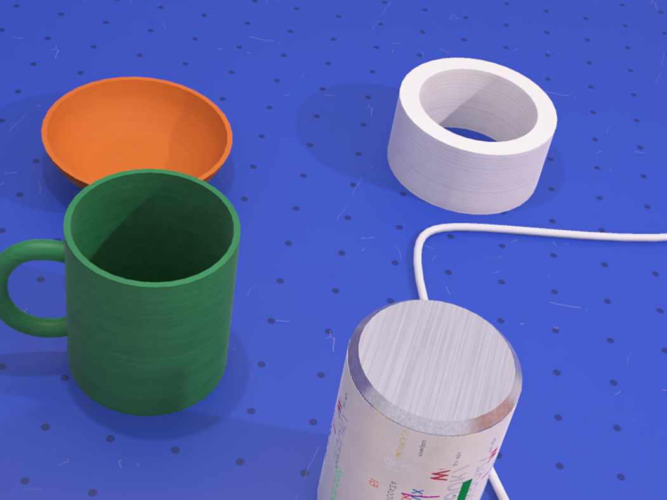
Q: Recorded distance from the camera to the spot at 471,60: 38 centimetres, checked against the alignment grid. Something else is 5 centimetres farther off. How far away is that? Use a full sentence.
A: It works out to 43 centimetres.
